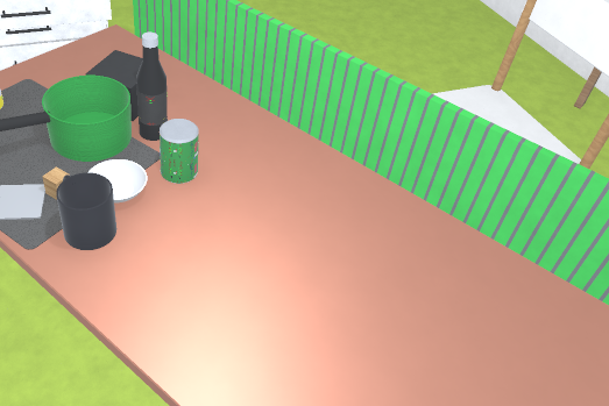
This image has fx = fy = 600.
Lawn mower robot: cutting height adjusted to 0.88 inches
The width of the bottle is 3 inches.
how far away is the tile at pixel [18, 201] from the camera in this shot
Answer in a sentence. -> The z-distance from the camera to the tile at pixel [18, 201] is 58 inches.
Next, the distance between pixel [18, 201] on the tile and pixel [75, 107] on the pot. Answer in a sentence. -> From pixel [18, 201] on the tile to pixel [75, 107] on the pot it is 15 inches.
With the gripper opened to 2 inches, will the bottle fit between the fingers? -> no
